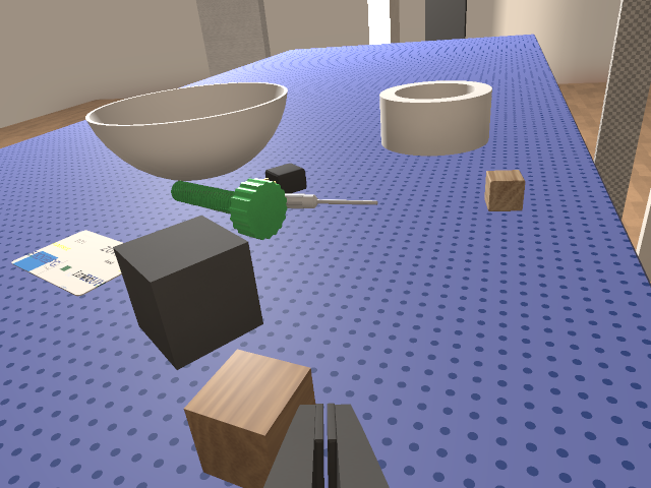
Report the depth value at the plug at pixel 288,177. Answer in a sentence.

The camera sees the plug at pixel 288,177 at a depth of 37.7 centimeters.

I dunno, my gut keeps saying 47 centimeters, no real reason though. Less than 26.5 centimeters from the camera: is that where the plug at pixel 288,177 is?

no

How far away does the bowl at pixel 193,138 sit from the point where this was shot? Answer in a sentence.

The range from the camera to the bowl at pixel 193,138 is 37.7 centimeters.

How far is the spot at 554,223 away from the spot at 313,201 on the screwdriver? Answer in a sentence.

A straight line from the spot at 313,201 on the screwdriver to the spot at 554,223 would be 16 centimeters long.

